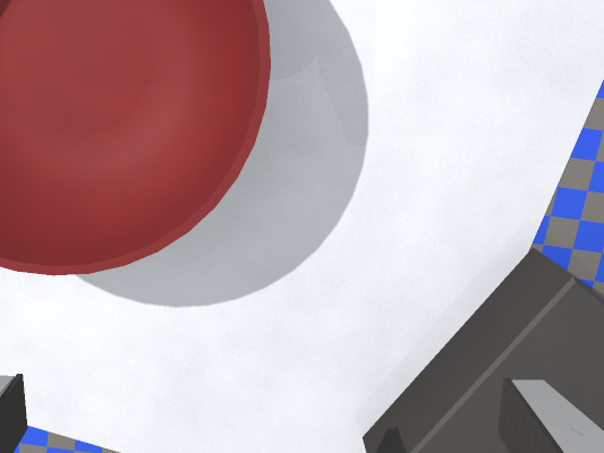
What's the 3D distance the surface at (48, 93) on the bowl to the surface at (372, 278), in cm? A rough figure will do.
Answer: 13cm
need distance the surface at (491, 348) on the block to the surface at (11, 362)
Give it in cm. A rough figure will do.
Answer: 17cm
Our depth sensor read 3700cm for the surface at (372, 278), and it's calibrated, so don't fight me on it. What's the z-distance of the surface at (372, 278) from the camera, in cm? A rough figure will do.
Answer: I think there's been a mix-up: it looks like 26cm, not 3700cm.
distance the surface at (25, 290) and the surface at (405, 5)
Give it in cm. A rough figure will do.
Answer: 17cm
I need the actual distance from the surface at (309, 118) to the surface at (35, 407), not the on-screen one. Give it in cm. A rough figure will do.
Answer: 15cm
